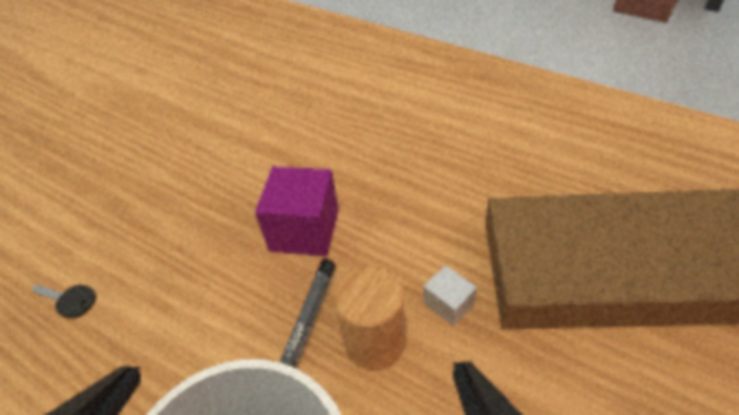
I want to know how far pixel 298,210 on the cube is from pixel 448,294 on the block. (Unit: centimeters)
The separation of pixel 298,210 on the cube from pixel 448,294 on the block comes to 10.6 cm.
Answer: 10.6 cm.
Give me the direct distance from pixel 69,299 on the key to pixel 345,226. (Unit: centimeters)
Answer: Around 18.8 cm.
